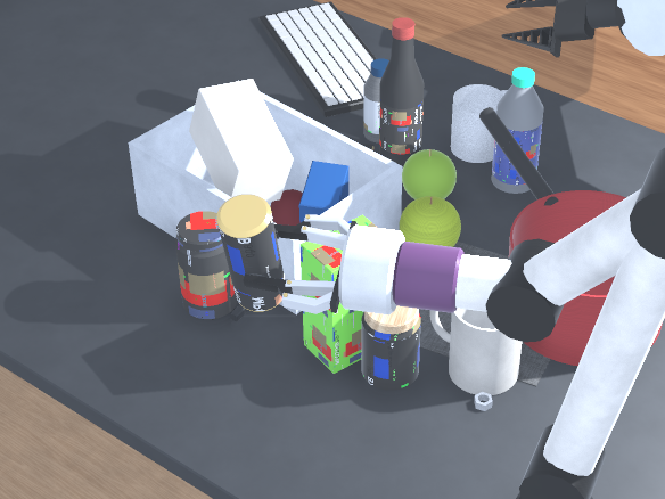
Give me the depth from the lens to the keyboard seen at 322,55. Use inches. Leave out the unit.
81.8
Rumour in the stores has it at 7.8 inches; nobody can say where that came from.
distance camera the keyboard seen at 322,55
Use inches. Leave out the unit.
81.8
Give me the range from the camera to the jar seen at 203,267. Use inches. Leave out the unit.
62.1
